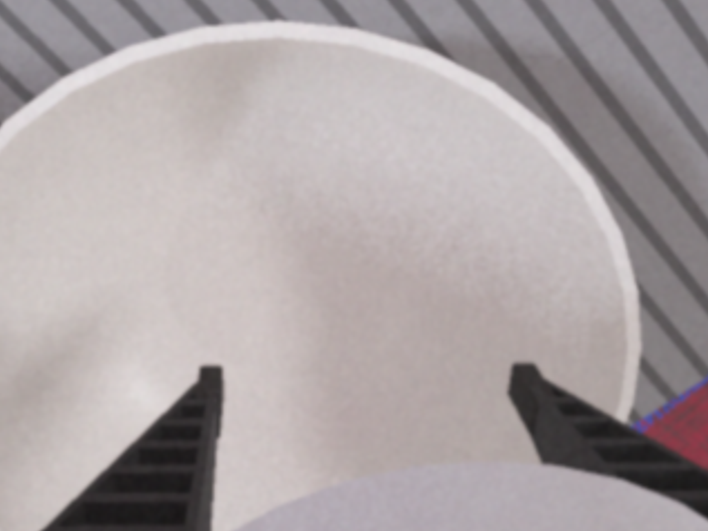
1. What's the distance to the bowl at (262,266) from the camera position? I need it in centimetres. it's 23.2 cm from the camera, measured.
23.2
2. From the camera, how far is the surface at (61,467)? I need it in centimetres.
20.9
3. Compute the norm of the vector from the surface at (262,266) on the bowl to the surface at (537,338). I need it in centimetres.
8.6
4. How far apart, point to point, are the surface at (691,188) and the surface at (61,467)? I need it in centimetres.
21.5
